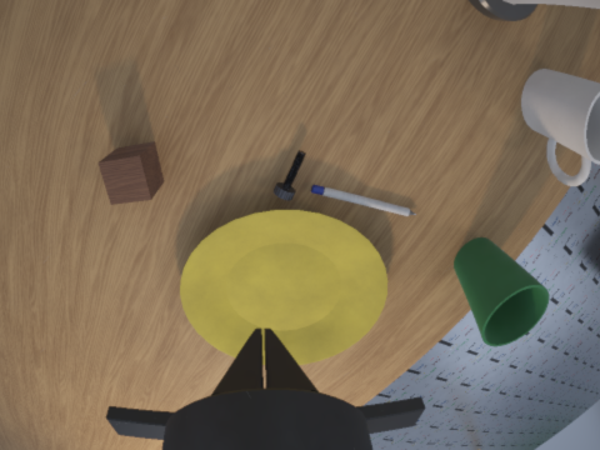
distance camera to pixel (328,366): 45.9 cm
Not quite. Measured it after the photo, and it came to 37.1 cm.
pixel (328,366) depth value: 37.1 cm
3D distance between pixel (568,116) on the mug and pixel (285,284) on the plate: 26.5 cm
